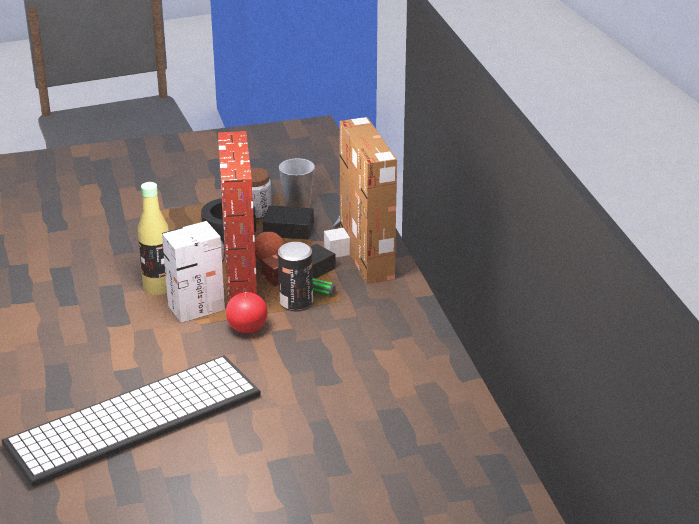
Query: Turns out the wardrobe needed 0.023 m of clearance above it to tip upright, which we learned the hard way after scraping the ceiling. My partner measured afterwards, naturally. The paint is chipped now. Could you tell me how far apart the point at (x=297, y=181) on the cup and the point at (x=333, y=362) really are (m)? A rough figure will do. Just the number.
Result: 0.5
